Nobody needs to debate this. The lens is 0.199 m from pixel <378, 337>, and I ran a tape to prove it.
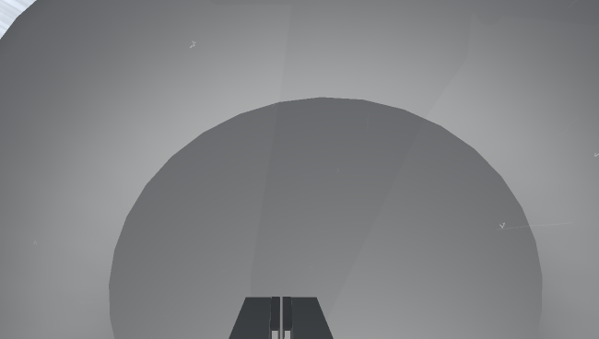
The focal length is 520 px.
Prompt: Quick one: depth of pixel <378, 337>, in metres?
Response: 0.199 m

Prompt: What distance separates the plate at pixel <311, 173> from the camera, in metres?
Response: approximately 0.184 m

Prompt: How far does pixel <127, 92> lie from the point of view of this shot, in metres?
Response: approximately 0.168 m

